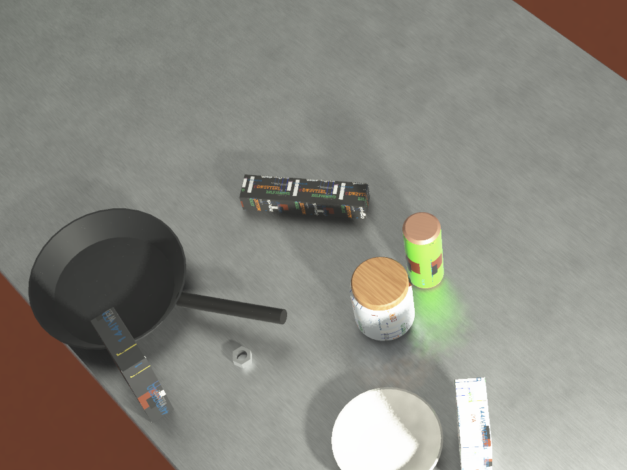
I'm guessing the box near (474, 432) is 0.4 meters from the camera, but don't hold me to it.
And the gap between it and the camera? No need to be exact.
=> 1.5 meters or so.
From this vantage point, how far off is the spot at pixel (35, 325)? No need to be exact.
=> Looks like 2.8 meters.
